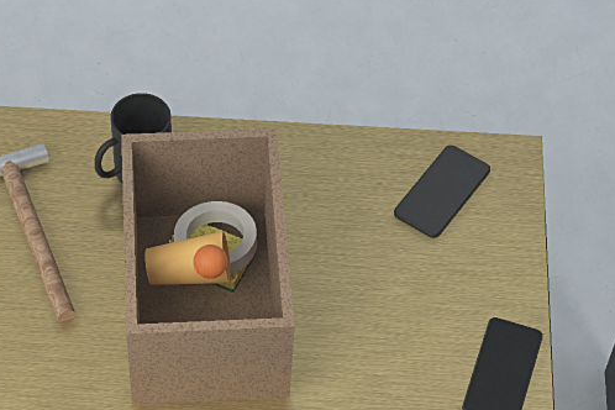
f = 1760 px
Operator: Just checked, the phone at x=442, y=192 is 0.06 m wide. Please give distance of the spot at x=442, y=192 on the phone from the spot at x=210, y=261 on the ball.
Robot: Straight line: 0.34 m.
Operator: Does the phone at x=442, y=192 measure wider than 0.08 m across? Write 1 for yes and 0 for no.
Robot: 0
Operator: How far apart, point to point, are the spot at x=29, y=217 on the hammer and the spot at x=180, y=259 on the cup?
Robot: It comes to 0.22 m.
